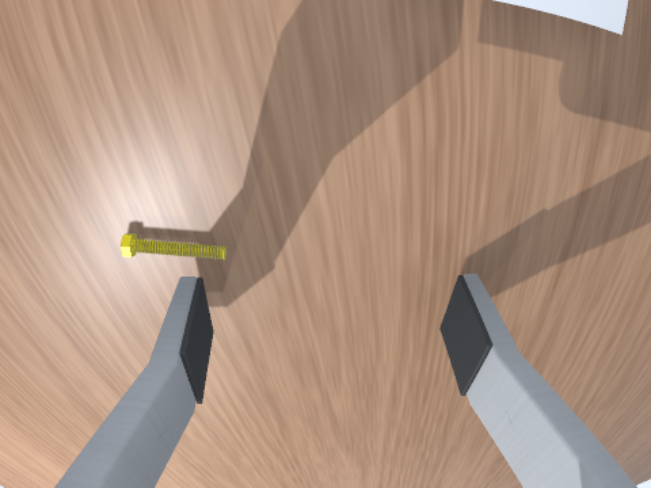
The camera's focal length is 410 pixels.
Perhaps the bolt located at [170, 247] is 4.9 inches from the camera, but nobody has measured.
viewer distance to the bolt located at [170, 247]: 4.1 inches
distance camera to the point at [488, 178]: 3.9 inches
